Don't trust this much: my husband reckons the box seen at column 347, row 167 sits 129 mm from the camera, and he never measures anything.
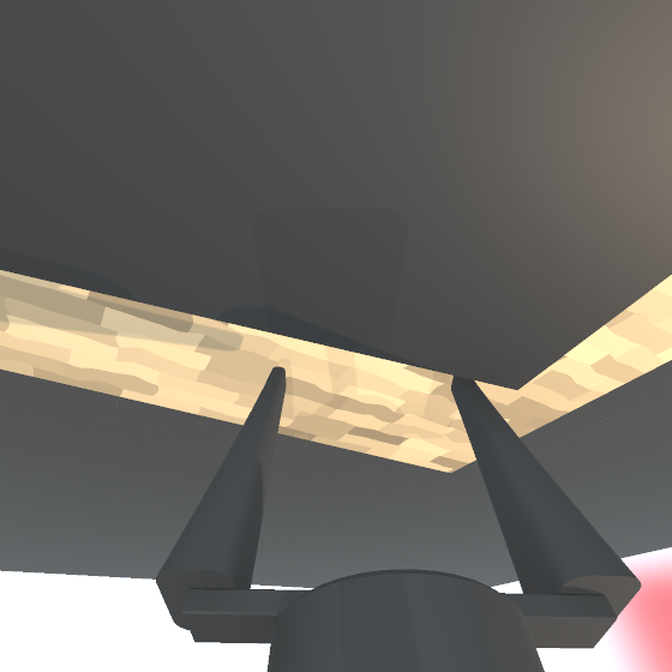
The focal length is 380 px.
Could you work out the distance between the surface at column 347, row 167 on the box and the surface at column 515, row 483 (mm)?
around 113 mm
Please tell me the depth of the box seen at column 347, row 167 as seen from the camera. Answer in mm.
around 99 mm
